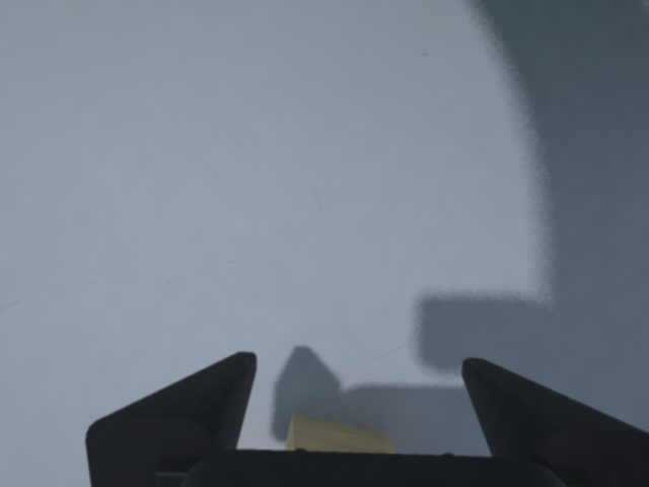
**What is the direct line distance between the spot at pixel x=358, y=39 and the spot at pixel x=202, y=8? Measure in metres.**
0.08 m

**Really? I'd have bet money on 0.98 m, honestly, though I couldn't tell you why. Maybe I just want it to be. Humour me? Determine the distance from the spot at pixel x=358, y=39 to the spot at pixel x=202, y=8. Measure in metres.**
0.08 m

